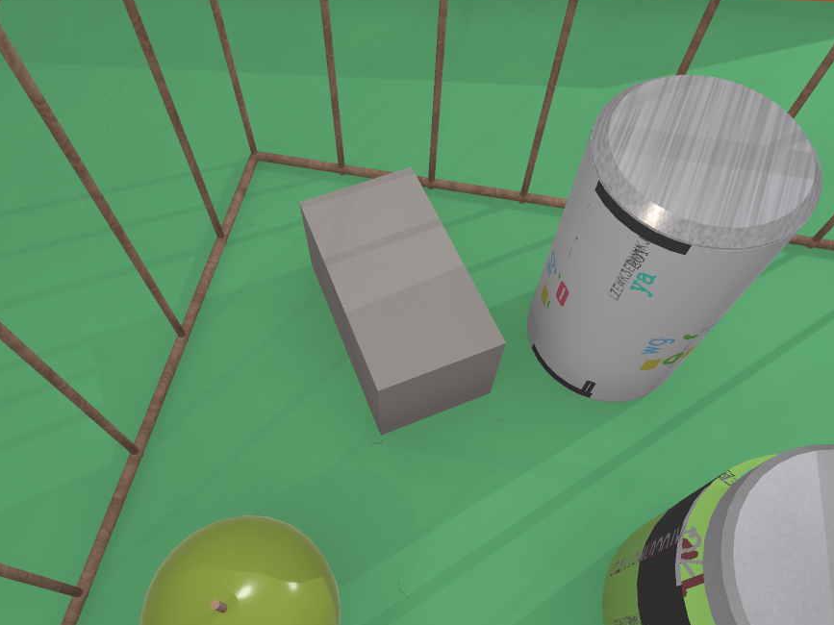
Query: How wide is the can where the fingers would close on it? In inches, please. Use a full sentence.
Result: Edge to edge, the can spans 2.5 inches.
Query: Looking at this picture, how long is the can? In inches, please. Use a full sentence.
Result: The overall length of the can works out to 5 inches.
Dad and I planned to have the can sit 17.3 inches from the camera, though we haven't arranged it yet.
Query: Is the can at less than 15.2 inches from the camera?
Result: Yes
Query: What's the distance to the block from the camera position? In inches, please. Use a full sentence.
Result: The range from the camera to the block is 10 inches.
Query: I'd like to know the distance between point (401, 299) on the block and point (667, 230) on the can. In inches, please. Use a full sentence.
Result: The segment joining point (401, 299) on the block and point (667, 230) on the can has a length of 4 inches.
